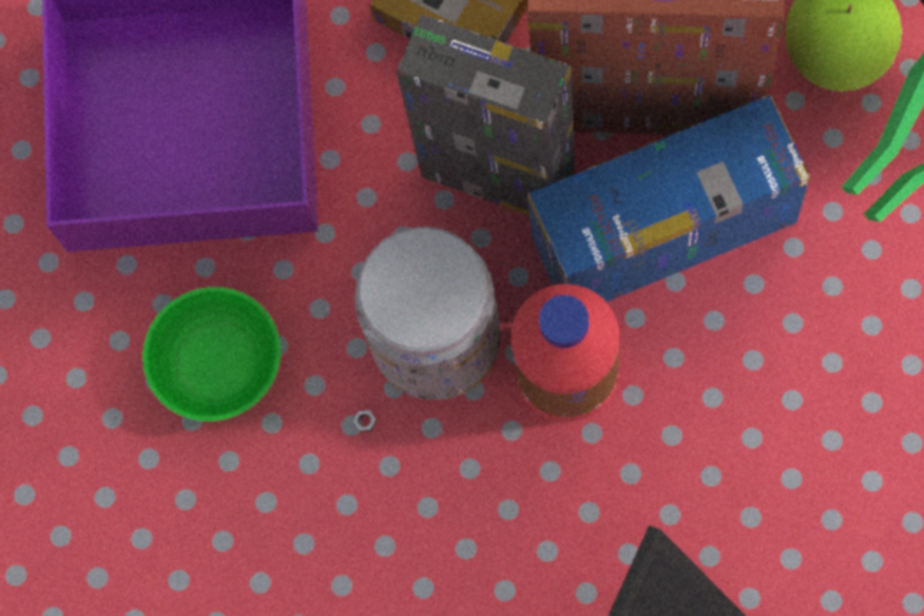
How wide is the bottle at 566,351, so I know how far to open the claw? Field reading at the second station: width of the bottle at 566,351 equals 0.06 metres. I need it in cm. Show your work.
Real span ≈ 6.0 cm (given)
There's nothing to calculate: the width is 6.0 cm.
